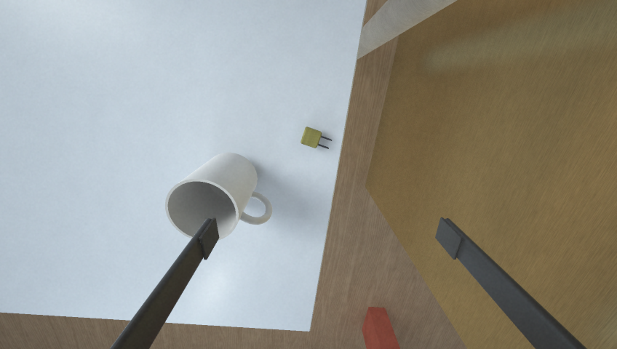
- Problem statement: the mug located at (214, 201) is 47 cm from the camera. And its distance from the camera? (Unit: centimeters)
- 47 cm
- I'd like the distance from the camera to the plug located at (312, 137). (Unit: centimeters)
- 43.5 cm
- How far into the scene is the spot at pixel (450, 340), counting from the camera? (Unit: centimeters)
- 258.3 cm
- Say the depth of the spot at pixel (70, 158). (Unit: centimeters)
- 46.5 cm
